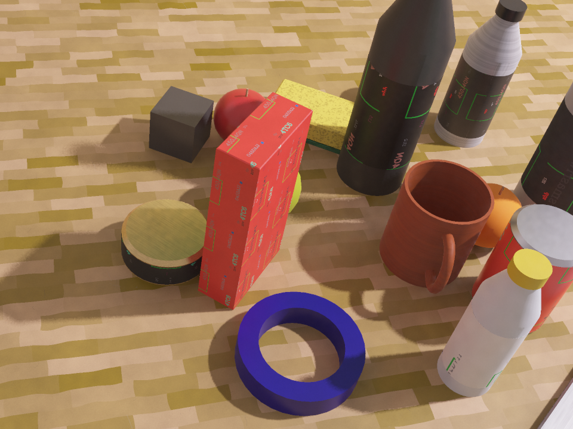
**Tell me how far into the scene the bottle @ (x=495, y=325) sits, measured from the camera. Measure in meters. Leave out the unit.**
0.597

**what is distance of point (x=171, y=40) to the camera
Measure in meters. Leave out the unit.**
0.966

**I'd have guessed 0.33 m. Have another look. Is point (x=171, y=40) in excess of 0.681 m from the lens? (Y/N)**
Y

